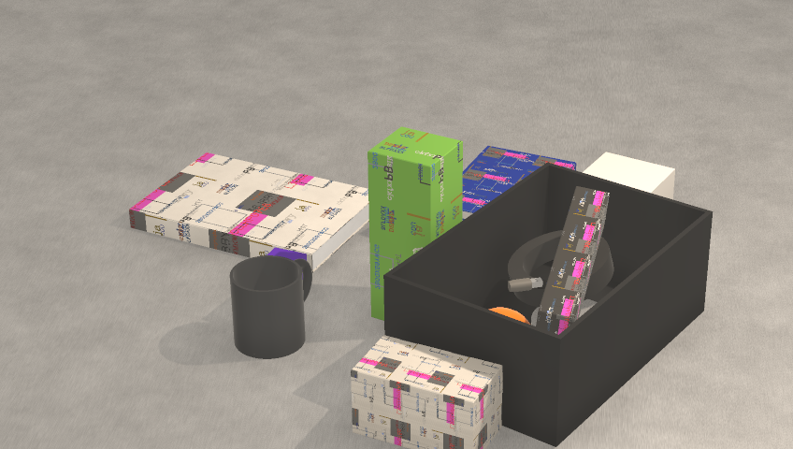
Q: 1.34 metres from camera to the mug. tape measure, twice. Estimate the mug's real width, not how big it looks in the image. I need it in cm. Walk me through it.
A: Distance = 134.0 cm (your figure)
Edges: (232, 307), (303, 307)
Apparent size = 303 - 232 = 71 px
Focal length ≈ 1680 px
Real size = distance × apparent size / focal length = 134.0 × 71 / 1680 = 5.7 cm
